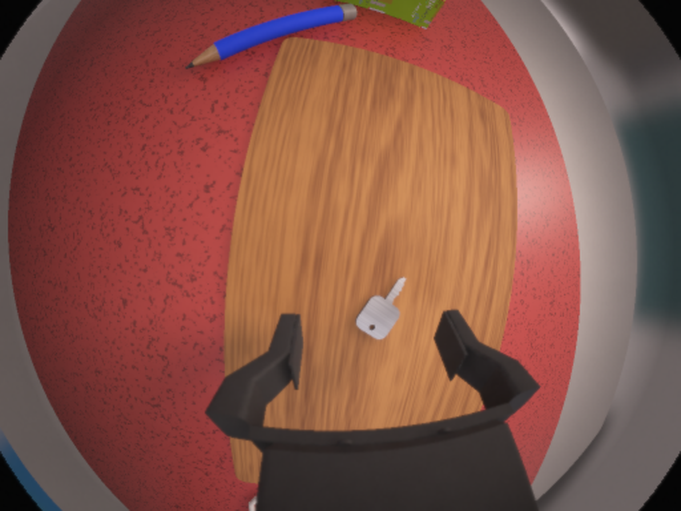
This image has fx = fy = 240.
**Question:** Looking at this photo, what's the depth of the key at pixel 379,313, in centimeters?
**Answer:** approx. 14.7 cm

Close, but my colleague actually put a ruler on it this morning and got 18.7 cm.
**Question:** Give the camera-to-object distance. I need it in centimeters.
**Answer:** 18.7 cm

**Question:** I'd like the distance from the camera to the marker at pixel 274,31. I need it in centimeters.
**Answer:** approx. 15.4 cm

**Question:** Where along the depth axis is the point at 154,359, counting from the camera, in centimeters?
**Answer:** approx. 15.7 cm

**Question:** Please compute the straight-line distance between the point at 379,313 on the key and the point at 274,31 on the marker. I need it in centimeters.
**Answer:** approx. 27.4 cm

